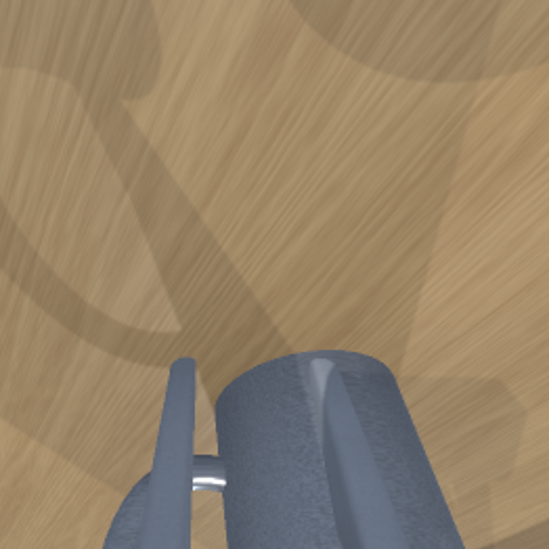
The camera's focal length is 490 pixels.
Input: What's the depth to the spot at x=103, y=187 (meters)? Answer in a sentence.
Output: It's about 0.1 metres away.
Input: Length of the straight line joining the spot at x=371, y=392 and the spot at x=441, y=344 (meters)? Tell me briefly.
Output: Estimated: 0.031 metres.
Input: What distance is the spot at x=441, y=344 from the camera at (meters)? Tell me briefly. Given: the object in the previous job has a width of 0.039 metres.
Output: 0.169 metres from the camera.
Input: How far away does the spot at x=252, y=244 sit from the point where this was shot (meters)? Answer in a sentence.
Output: The depth is 0.12 metres.
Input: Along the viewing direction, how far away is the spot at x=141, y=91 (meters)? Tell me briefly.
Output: Approximately 0.086 metres.
